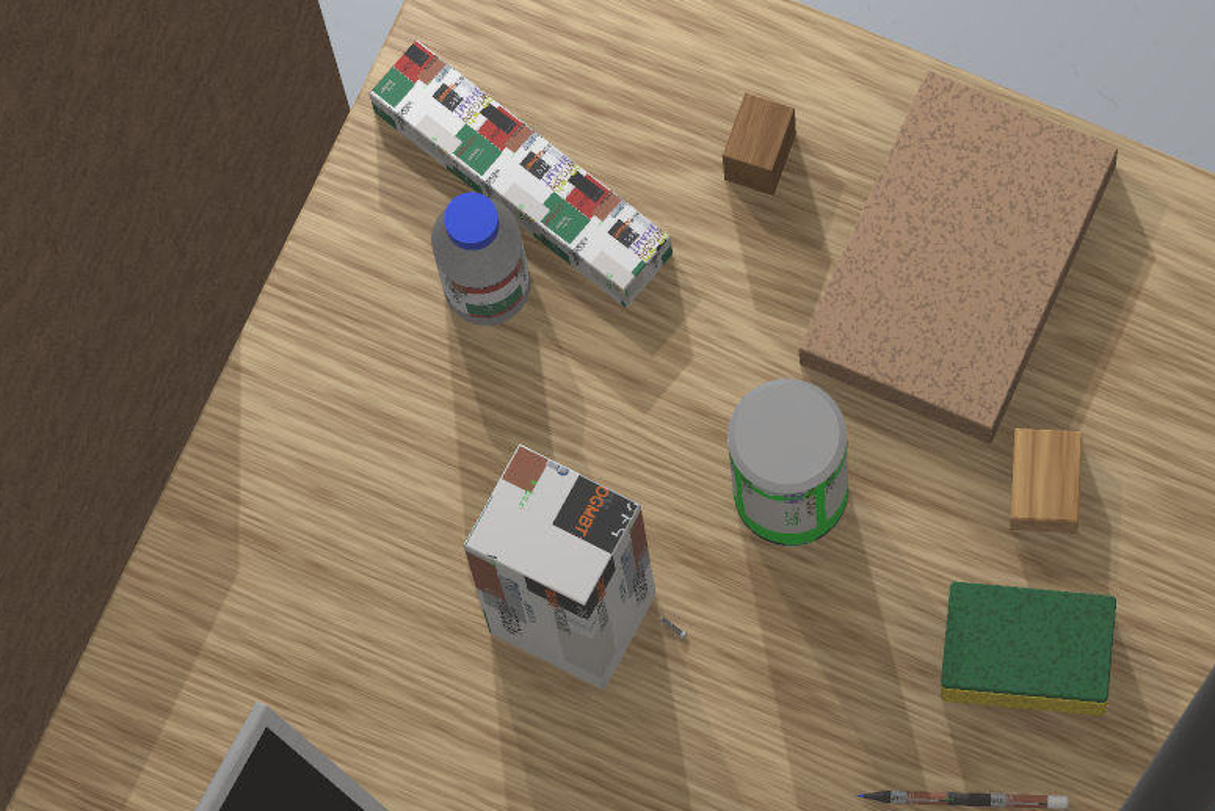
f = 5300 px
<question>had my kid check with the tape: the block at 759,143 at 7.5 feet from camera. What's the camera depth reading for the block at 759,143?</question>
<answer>It's 7.5 feet, as stated.</answer>
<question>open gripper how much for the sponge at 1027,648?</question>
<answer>0.2 feet</answer>
